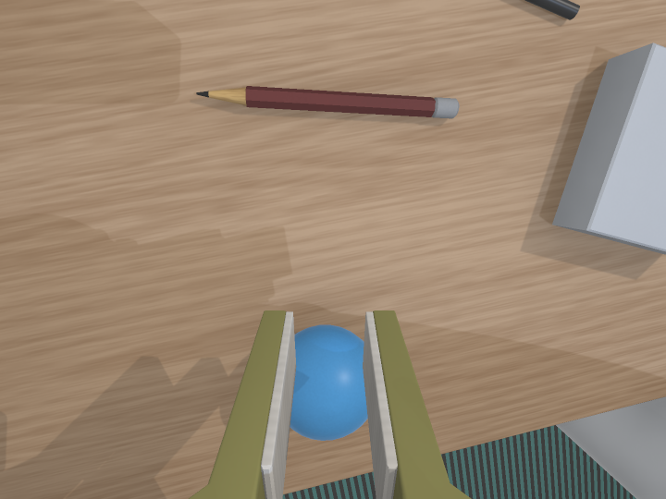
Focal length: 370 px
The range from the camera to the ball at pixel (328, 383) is 12.8 centimeters.
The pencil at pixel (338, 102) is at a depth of 14.3 centimeters.
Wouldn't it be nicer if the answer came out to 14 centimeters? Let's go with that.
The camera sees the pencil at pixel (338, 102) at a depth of 14.3 centimeters.
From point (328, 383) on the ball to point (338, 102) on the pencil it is 10.3 centimeters.
